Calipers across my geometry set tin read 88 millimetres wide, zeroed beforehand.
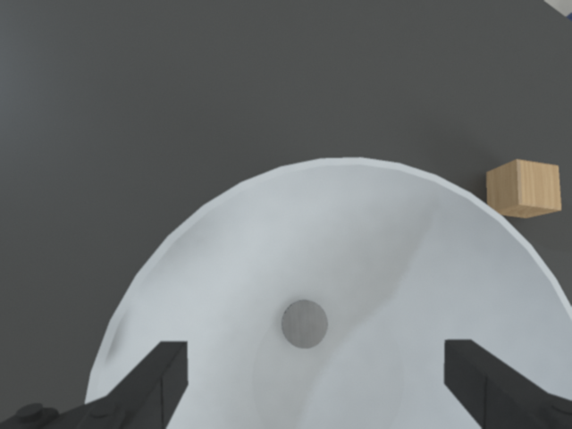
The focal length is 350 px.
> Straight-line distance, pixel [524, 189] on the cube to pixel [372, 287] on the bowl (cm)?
approximately 9.7 cm
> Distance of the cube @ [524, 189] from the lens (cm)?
approximately 18.7 cm
